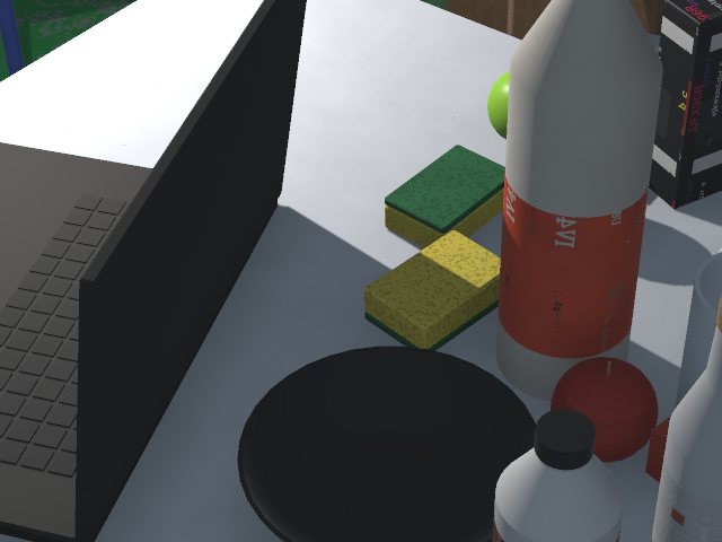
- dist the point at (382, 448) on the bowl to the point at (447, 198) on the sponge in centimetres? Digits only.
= 23.1
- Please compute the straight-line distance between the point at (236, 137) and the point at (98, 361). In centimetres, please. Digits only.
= 21.3
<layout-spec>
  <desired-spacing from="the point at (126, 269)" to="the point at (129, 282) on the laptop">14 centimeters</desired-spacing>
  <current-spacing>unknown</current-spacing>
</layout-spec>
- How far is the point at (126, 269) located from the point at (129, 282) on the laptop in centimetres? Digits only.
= 1.4
